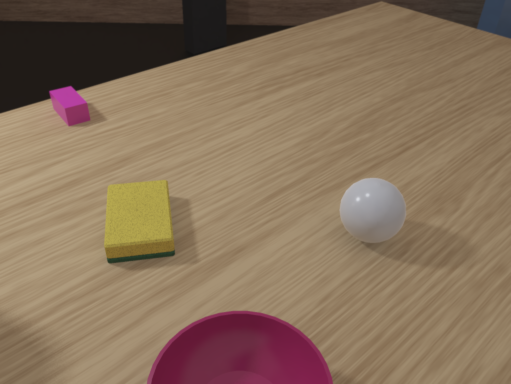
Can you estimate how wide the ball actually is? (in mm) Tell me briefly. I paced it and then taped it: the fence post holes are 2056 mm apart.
Roughly 64 mm.
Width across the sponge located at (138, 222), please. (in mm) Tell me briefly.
About 65 mm across.
